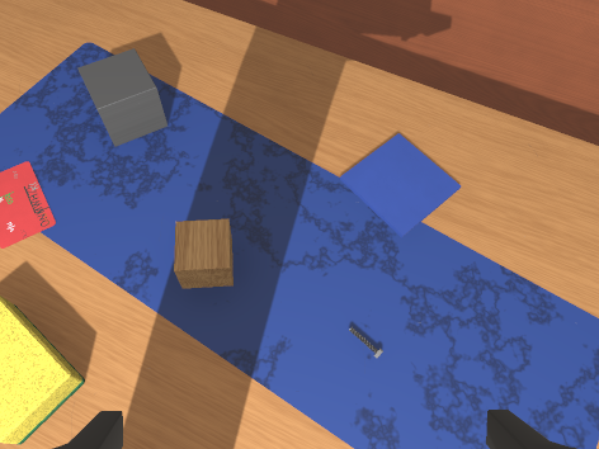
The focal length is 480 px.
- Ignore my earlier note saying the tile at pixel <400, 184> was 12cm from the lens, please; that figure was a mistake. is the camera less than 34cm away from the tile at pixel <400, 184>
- no
